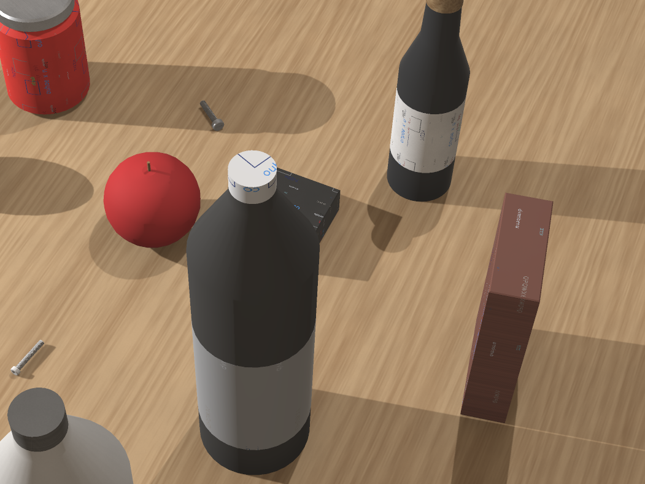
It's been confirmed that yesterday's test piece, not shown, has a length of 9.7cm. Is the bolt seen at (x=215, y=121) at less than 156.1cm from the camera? yes
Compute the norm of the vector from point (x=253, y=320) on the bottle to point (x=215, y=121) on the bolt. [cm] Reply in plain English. That's roughly 42cm.
